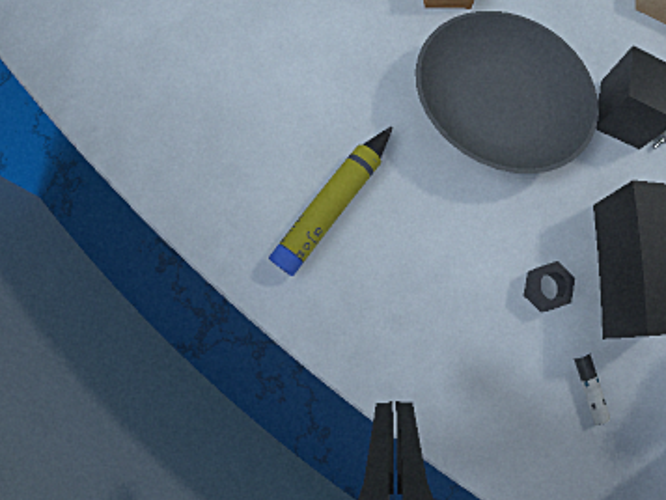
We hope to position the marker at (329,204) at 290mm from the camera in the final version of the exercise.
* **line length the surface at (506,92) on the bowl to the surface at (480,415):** 203mm
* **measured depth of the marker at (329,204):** 253mm
